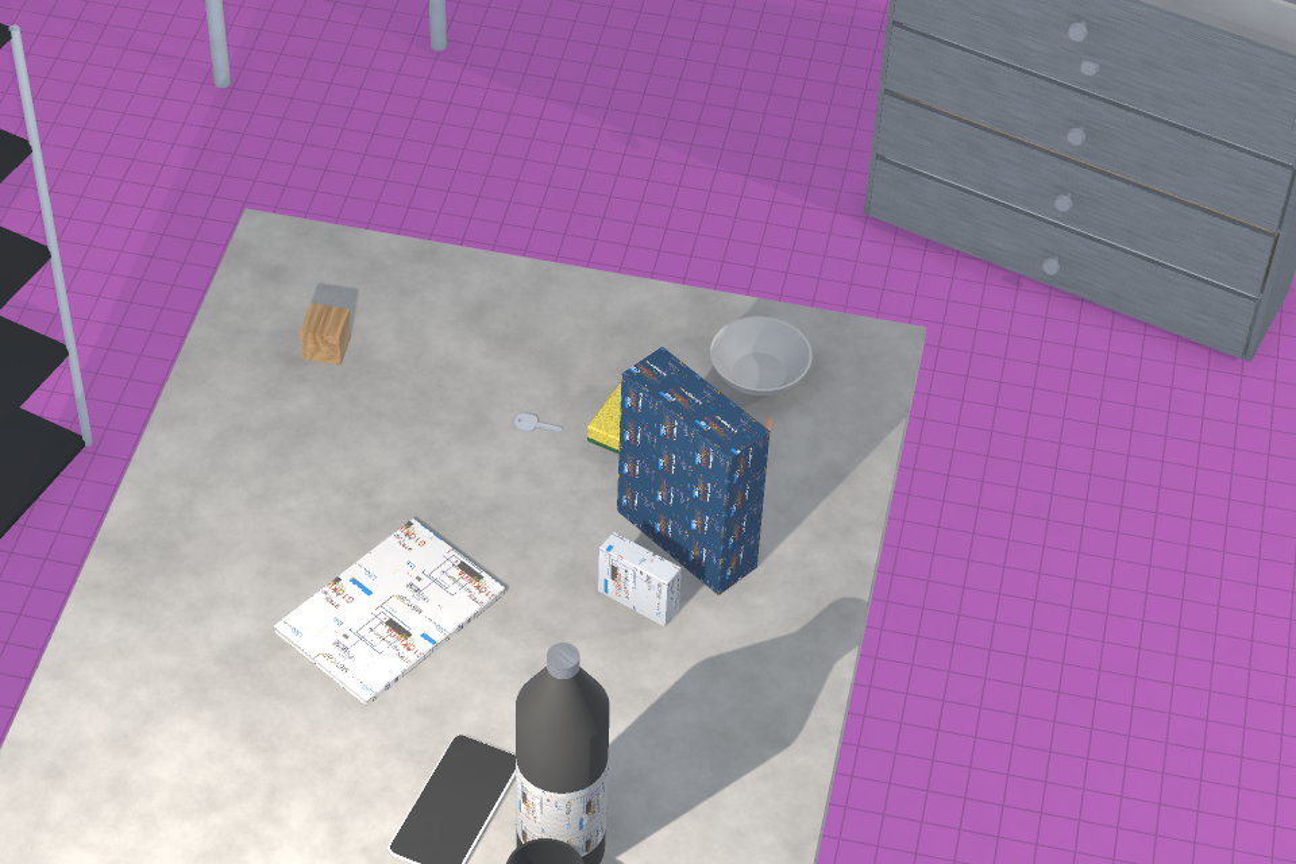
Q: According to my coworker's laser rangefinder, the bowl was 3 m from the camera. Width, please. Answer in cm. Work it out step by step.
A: Depth ≈ 300.0 cm (given)
Edges: (710, 355), (812, 355)
Span in pixels = 812 - 710 = 102 px
Focal length ≈ 2800 px
Actual span = depth * span in pixels / focal length = 300.0 * 102 / 2800 = 10.9 cm
